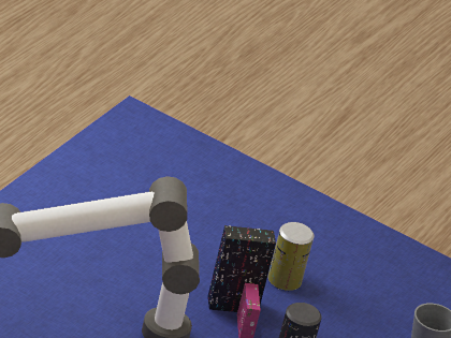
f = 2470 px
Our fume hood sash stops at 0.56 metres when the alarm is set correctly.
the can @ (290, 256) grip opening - 0.06 metres
